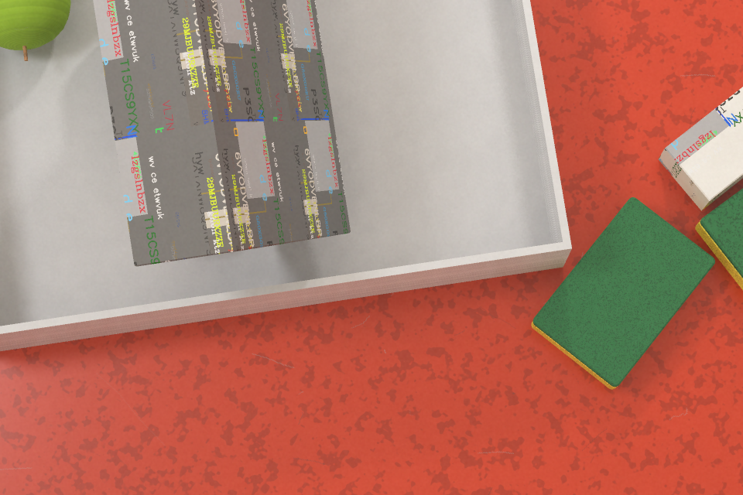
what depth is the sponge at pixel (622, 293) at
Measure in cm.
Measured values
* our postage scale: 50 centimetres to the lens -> About 113.9 centimetres.
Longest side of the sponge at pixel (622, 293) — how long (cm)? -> 11 centimetres end to end.
